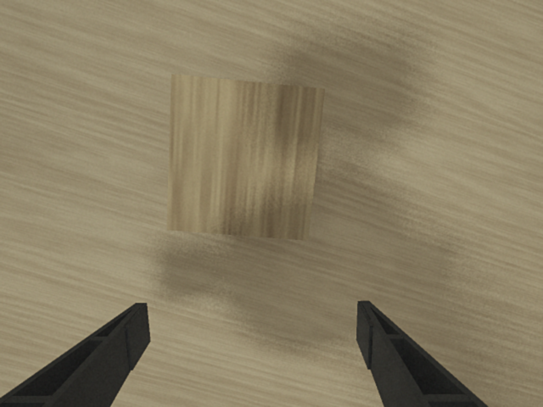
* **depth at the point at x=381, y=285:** 16 centimetres
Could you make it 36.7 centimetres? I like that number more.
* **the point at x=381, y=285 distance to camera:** 16 centimetres
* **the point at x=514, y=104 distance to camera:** 14.6 centimetres
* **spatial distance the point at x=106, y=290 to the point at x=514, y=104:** 20 centimetres
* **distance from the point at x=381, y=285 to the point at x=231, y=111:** 10.8 centimetres
